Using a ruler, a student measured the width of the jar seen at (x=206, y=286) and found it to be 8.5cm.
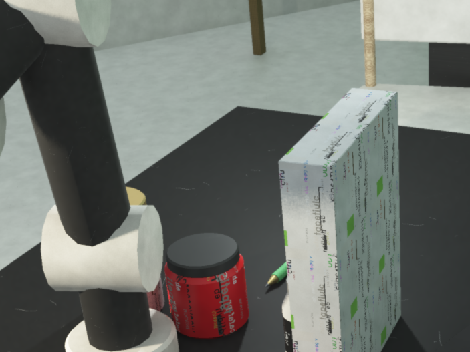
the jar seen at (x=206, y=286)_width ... 8.5cm
